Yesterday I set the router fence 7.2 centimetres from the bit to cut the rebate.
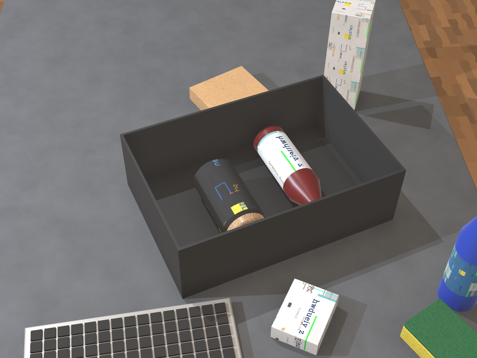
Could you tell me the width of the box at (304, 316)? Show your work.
Distance: about 98.9 cm
Edge pixels: (281, 306), (328, 325)
Span in pixels = sqrt((328 - 281)^2 + (325 - 306)^2) = 51 px
Focal length: about 690 px
True span = distance * span in pixels / focal length = 98.9 * 51 / 690 = 7.3 cm
